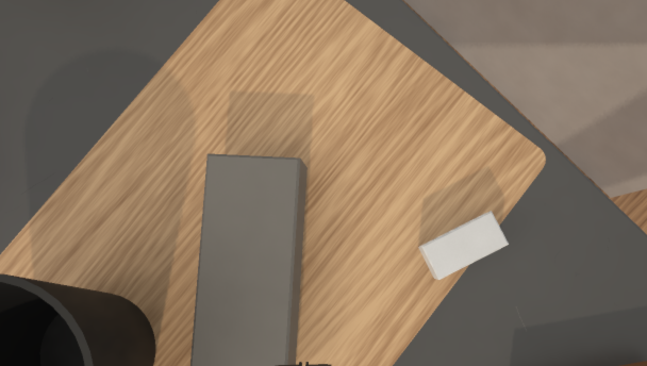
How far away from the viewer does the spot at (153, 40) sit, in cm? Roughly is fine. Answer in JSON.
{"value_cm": 30}
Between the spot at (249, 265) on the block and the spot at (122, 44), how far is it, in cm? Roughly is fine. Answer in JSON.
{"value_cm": 15}
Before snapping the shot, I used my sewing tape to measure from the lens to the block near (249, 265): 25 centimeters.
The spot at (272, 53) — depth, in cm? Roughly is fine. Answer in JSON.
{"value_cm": 30}
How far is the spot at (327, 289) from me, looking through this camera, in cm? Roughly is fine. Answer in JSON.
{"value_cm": 27}
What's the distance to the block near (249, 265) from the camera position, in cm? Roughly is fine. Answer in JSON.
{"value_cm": 25}
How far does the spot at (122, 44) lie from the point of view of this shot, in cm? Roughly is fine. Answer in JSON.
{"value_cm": 31}
